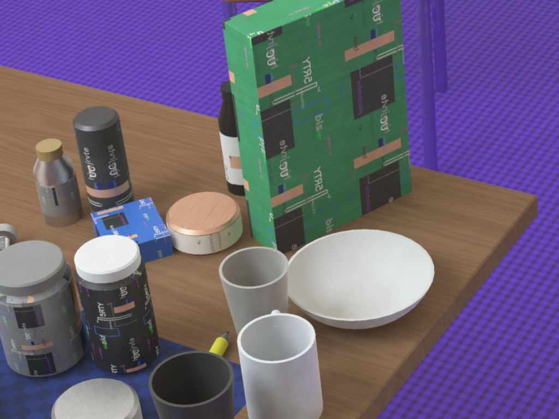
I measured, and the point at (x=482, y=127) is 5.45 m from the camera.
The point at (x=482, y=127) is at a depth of 5.45 m.
